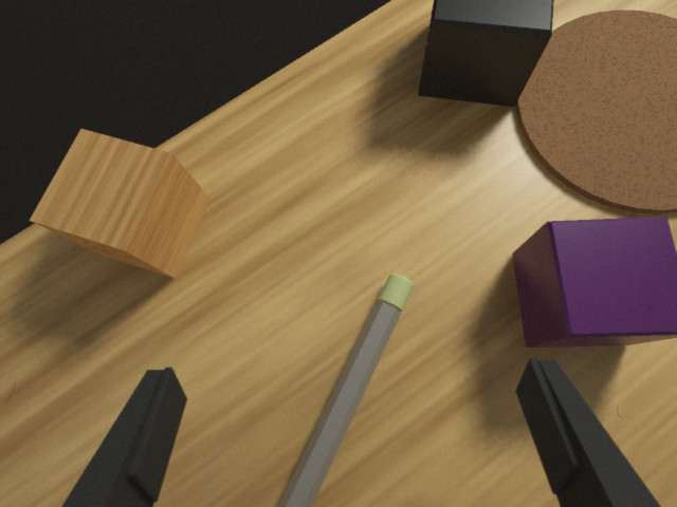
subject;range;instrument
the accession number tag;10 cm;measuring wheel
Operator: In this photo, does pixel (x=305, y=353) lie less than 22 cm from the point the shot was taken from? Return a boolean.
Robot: True
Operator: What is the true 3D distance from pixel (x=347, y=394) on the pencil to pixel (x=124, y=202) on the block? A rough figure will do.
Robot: 10 cm.
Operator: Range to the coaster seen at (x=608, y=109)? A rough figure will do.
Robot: 18 cm.
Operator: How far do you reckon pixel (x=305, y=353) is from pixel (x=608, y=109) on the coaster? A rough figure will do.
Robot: 17 cm.
